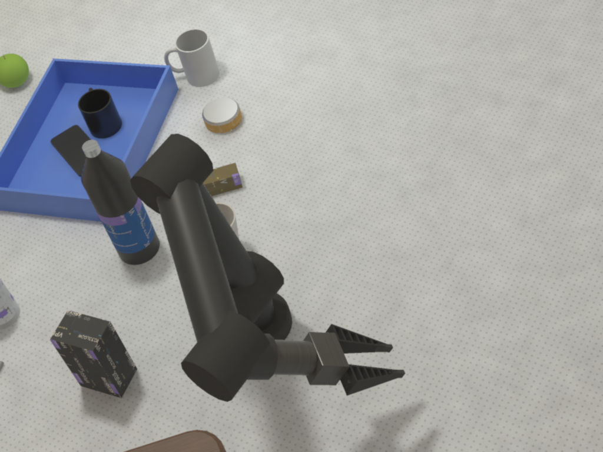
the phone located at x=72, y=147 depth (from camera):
7.7 ft
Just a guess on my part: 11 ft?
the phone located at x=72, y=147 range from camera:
7.7 ft
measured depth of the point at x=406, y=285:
6.5 ft
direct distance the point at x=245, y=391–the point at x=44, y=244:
1.9 ft
